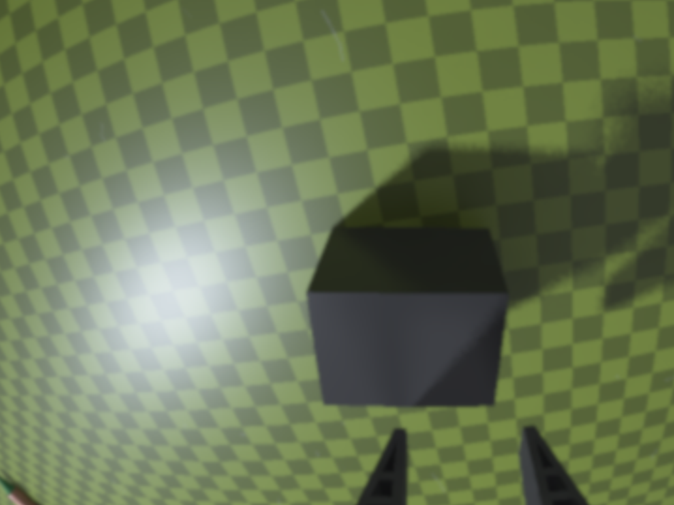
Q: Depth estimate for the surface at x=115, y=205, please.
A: about 14 cm
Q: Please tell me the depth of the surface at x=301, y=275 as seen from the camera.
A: about 14 cm
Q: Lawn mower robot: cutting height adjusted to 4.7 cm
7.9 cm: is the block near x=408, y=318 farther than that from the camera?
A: yes
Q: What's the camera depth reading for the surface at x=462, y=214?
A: about 12.3 cm
